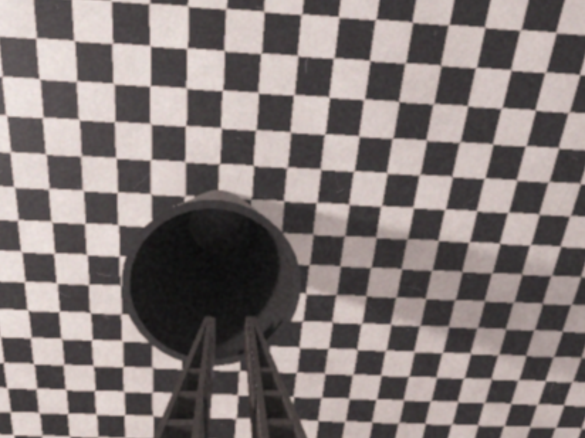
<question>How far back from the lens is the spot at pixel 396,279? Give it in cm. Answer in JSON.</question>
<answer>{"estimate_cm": 25.4}</answer>
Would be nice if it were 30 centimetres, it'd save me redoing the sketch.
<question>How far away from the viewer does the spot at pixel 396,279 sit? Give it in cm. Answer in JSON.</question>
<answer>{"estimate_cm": 25.4}</answer>
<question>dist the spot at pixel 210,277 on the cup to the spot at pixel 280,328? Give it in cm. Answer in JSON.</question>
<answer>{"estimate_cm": 7.4}</answer>
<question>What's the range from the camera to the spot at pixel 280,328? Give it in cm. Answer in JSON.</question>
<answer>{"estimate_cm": 12.3}</answer>
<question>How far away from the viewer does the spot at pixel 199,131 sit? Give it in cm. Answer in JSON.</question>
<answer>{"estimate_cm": 20.5}</answer>
